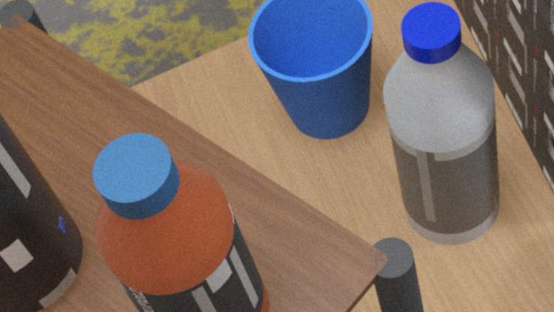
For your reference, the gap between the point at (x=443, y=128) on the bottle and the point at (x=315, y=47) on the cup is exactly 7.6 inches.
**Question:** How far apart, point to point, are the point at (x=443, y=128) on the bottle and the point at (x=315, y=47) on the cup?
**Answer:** 7.6 inches

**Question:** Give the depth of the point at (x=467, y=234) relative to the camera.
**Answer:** ~28.9 inches

